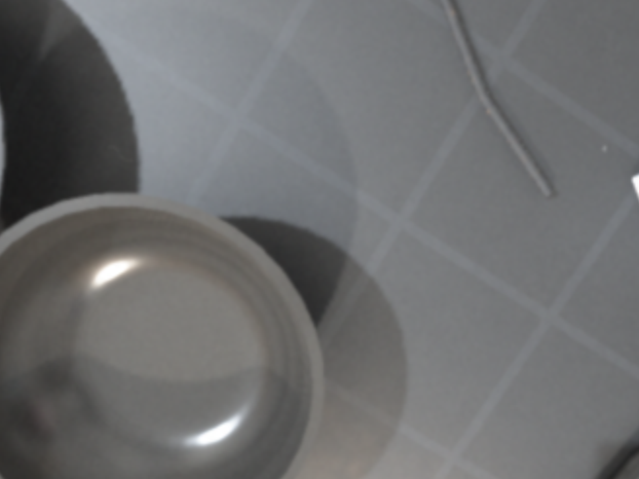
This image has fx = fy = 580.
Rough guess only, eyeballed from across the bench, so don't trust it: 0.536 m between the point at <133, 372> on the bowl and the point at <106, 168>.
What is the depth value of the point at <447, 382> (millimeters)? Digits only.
174

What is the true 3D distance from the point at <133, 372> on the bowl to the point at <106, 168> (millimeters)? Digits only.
60

